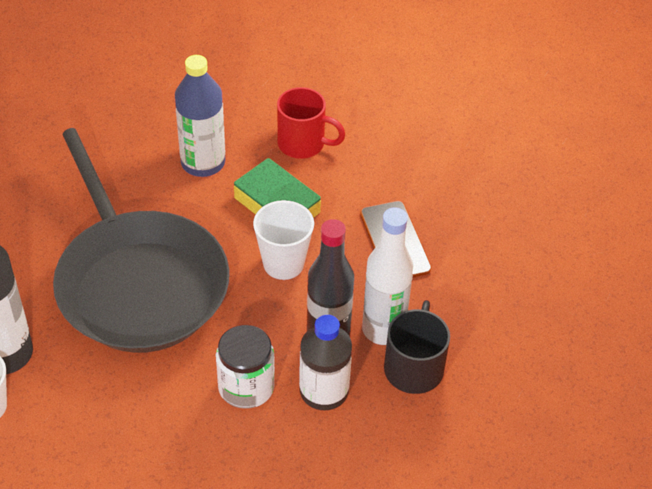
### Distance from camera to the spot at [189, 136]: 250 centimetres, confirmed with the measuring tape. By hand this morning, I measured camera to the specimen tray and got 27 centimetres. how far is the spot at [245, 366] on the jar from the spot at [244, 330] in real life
I get 8 centimetres.

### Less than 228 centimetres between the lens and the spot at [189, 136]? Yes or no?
no

